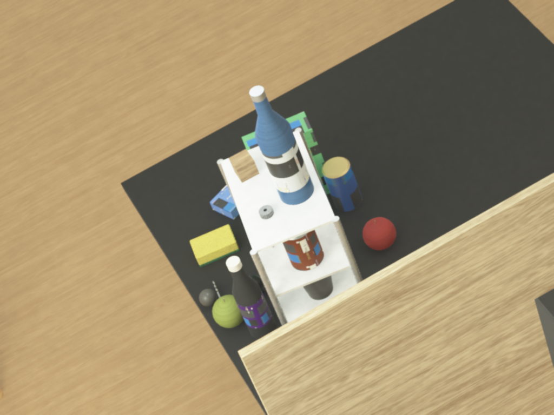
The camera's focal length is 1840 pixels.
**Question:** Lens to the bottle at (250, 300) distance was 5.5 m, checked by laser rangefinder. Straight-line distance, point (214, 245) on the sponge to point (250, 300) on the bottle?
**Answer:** ~0.44 m

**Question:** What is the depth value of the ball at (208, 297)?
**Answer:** ~5.74 m

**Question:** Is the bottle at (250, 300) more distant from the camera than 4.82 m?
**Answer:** yes

